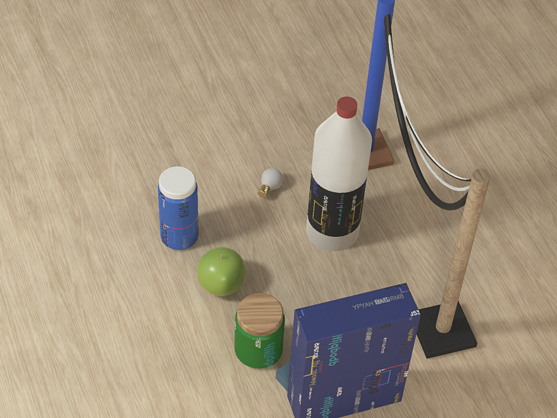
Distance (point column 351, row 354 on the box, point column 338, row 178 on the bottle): 1 foot
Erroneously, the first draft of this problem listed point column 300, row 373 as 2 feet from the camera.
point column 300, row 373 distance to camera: 6 feet
